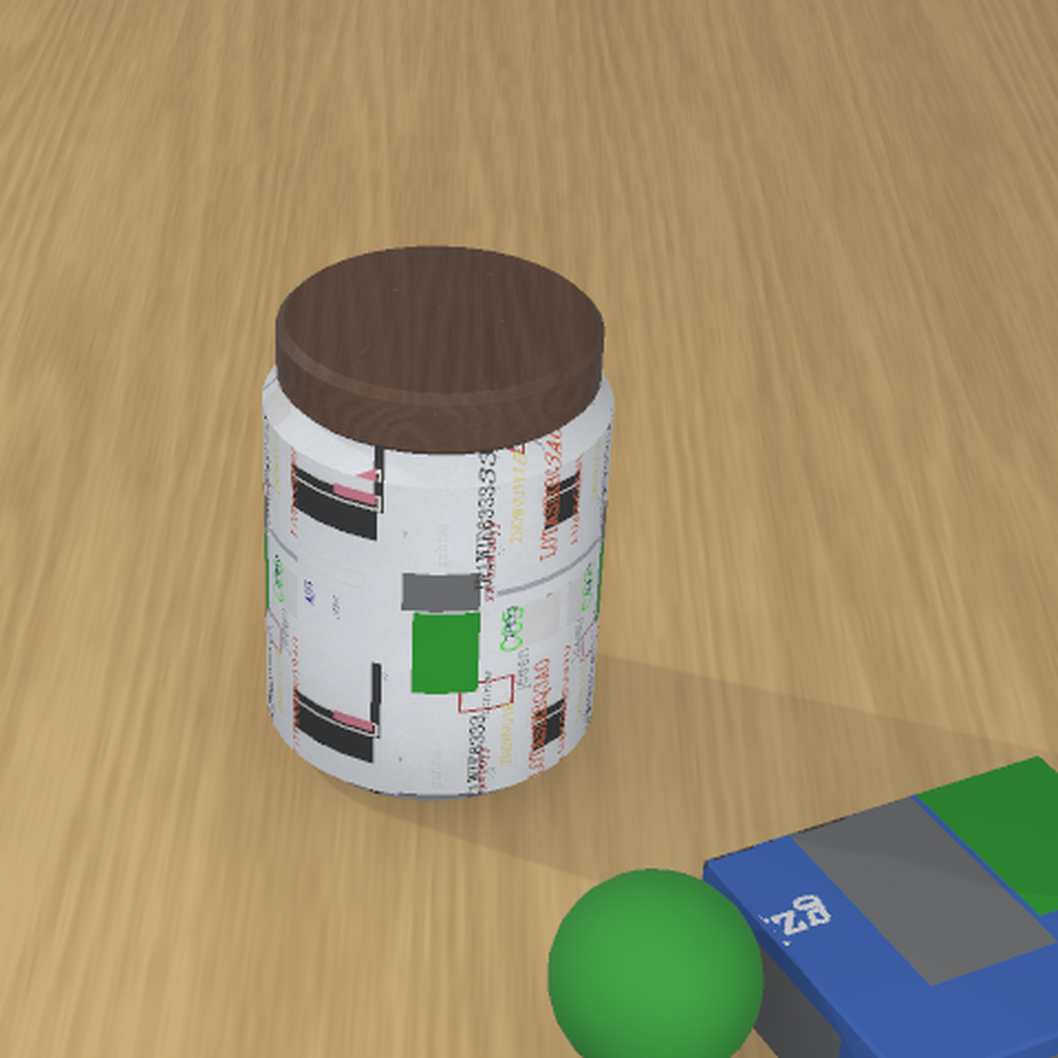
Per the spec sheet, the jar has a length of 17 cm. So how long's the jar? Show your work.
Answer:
Real size ≈ 17.0 cm (given)
No estimate is needed, so the answer is 17.0 cm.
